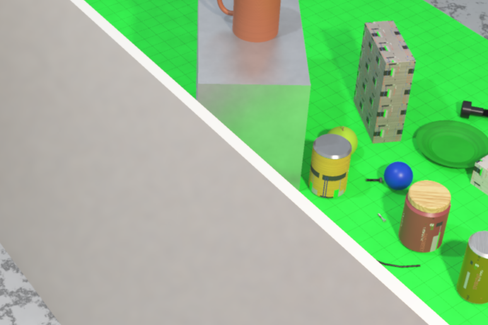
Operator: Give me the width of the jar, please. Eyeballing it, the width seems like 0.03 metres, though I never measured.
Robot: 0.08 metres
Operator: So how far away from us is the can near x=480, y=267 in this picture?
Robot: 1.7 metres
